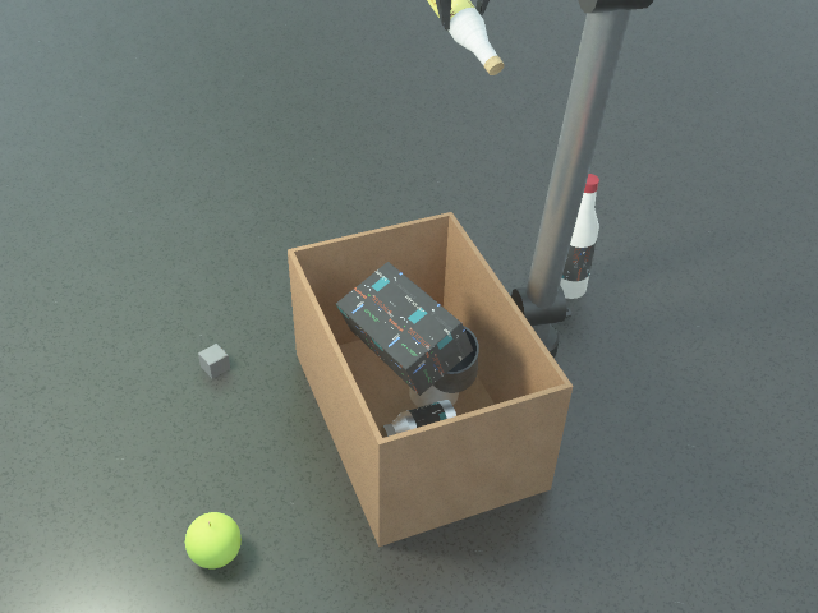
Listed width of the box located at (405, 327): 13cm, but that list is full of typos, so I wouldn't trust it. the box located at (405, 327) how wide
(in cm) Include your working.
Distance from the camera ≈ 125.4 cm
Endpoints: (377, 355), (431, 298)
Apparent size = √((431 − 377)² + (355 − 298)²) = 79 px
Focal length ≈ 930 px
Real size = distance from the camera × apparent size ÷ focal length = 125.4 × 79 ÷ 930 = 10.7 cm
